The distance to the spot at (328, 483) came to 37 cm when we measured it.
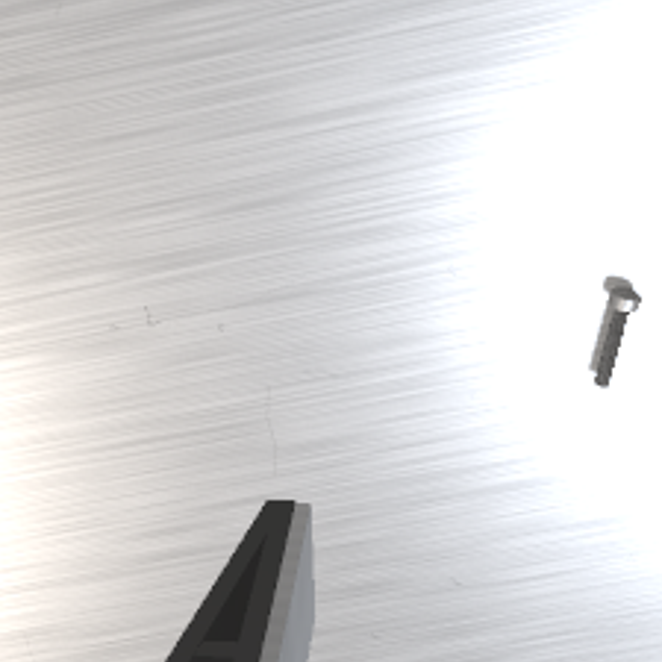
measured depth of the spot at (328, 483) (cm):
37
